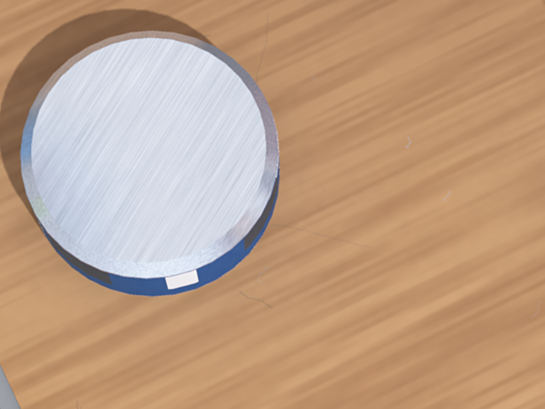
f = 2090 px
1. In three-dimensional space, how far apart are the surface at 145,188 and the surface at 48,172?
roughly 3.2 centimeters
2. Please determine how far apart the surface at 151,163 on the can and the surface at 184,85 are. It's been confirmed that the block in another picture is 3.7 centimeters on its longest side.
roughly 2.9 centimeters
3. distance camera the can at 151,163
roughly 68.2 centimeters
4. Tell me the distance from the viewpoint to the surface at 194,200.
roughly 67.8 centimeters
